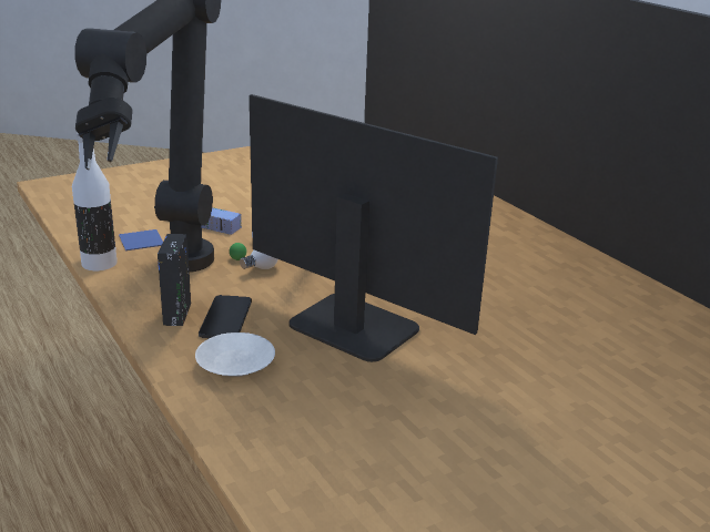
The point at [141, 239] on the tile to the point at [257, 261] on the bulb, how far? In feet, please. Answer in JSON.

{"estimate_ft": 1.1}

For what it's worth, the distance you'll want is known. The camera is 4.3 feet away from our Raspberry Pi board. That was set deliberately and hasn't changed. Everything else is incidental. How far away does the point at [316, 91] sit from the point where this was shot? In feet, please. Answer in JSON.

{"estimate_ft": 15}

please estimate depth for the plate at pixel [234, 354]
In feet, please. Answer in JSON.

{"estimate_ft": 5.1}

